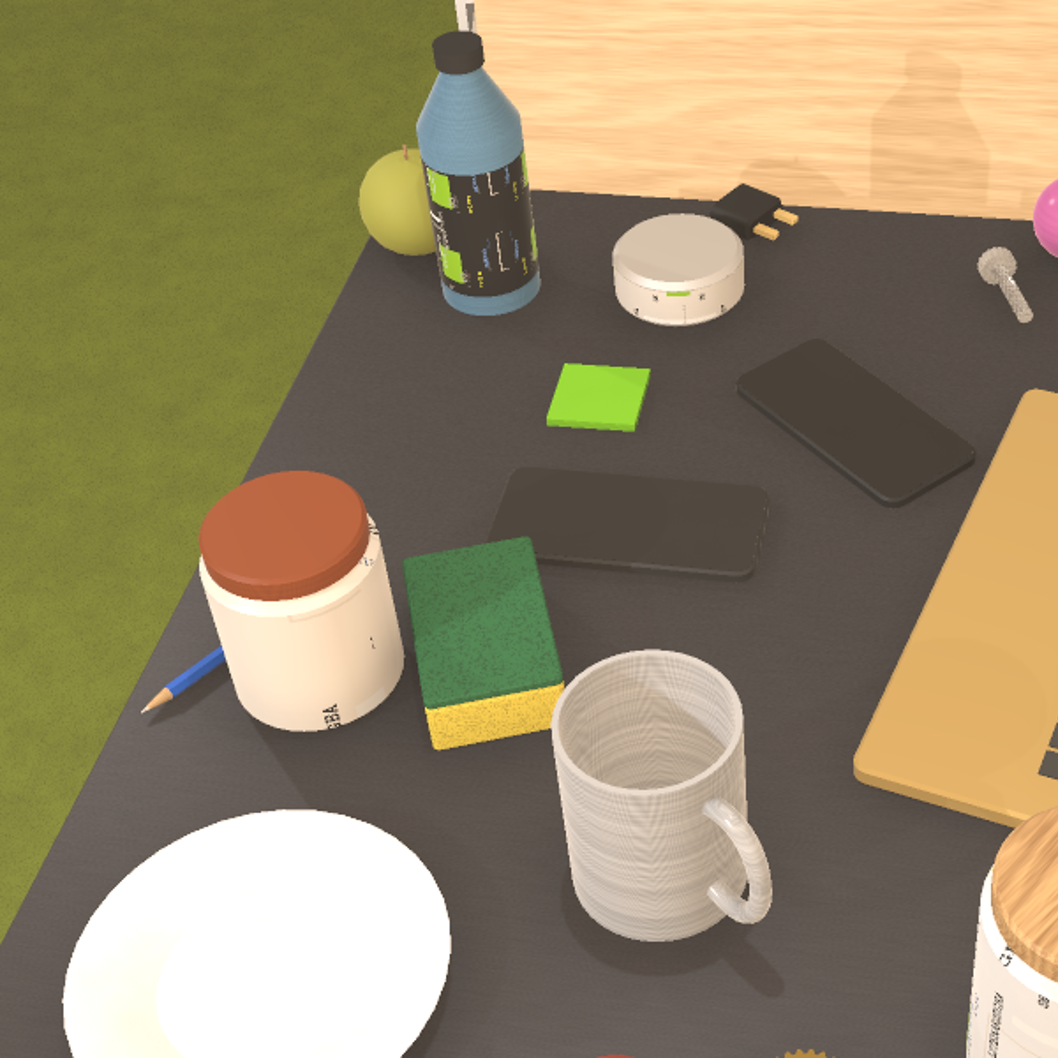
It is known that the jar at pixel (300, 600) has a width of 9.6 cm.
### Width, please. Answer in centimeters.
9.6 cm.

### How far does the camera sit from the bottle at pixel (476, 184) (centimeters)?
131.5 cm.

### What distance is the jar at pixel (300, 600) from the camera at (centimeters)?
103.1 cm.

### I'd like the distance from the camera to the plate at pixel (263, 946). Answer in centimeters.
98.9 cm.

